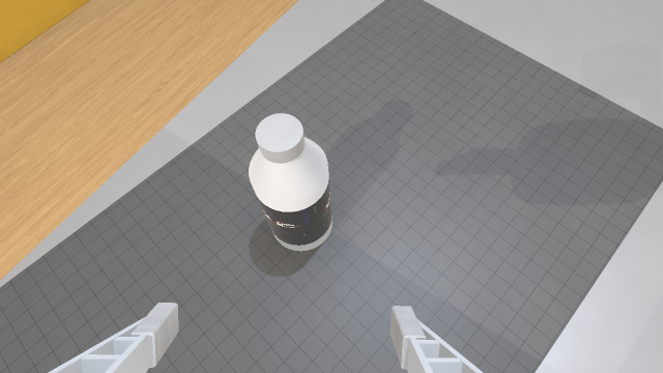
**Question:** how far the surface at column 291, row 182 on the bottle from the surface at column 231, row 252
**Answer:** 131 mm

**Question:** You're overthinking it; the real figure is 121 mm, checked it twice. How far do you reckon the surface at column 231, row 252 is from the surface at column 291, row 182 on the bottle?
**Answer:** 121 mm

